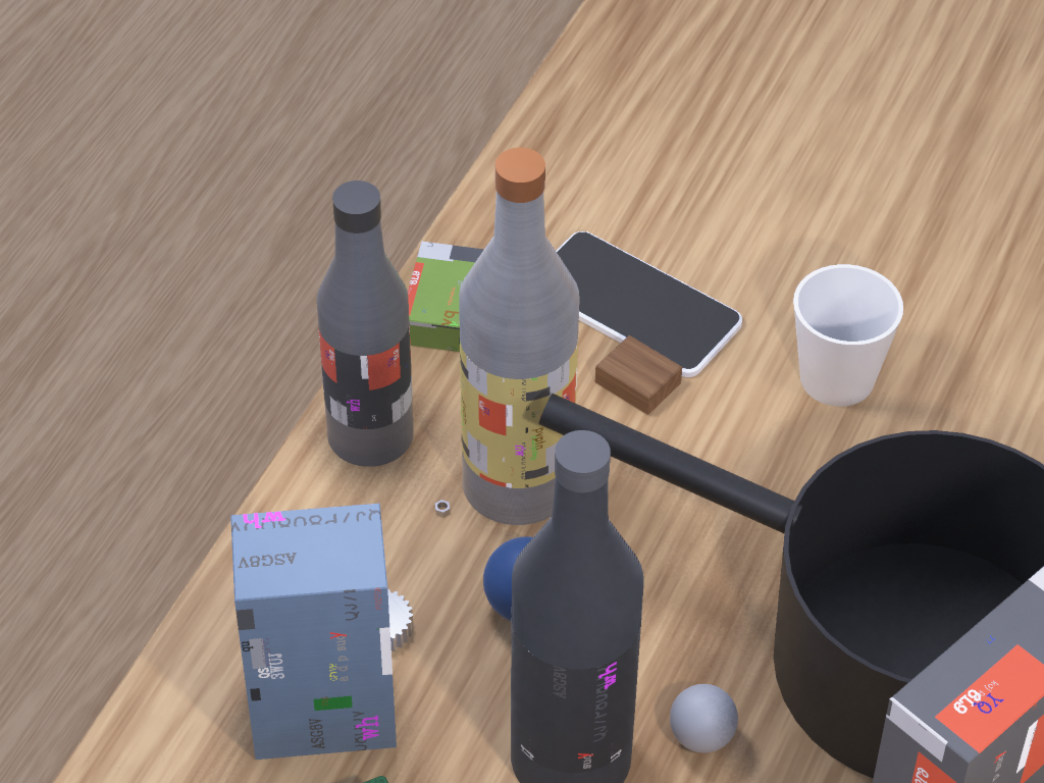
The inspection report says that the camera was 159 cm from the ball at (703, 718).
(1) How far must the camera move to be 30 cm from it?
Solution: 129 cm
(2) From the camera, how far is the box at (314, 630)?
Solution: 152 cm
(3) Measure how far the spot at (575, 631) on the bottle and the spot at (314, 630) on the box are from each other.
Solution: 17 cm
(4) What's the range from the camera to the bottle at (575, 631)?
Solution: 145 cm
